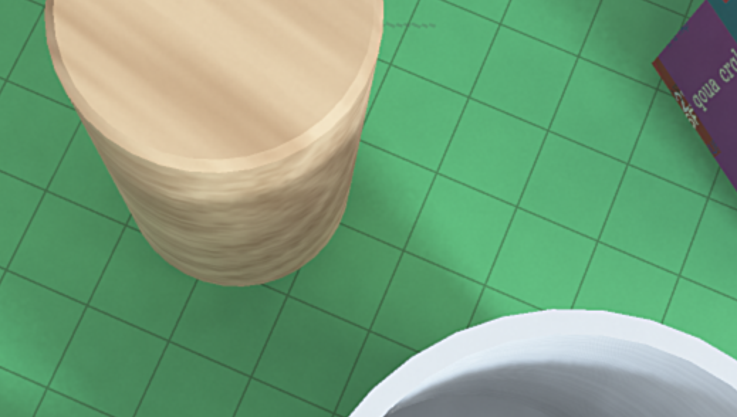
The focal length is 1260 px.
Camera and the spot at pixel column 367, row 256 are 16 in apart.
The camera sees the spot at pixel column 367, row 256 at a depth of 16 in.
